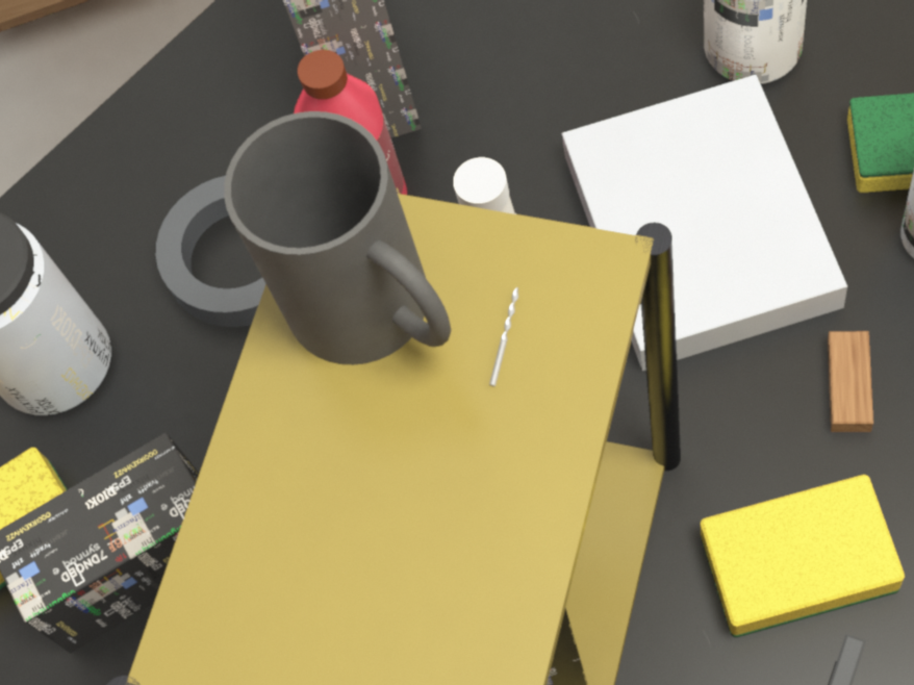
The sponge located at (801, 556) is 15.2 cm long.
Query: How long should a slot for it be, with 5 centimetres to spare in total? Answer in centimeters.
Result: That comes to 20.2 centimetres.
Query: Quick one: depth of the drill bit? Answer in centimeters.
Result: The depth is 104.8 centimetres.
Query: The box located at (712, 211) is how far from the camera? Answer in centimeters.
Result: The camera is 149.4 centimetres from the box located at (712, 211).
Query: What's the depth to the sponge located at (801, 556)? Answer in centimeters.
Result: That's 135.8 centimetres.
